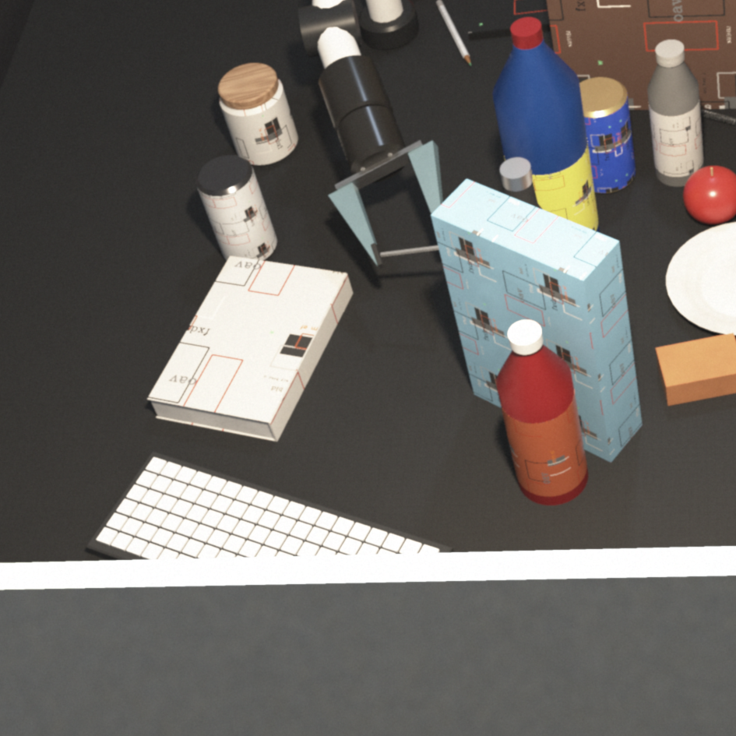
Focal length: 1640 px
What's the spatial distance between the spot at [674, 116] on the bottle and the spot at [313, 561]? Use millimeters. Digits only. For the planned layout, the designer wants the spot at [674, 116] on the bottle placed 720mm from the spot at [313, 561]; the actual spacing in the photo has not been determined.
913
